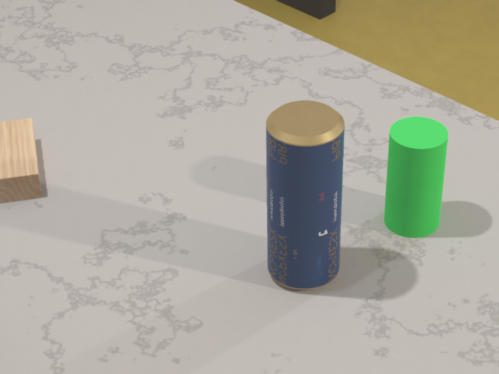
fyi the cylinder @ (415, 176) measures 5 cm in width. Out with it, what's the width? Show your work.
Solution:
Real span ≈ 5.0 cm (from the question)
There's nothing to calculate: the width is 5.0 cm.
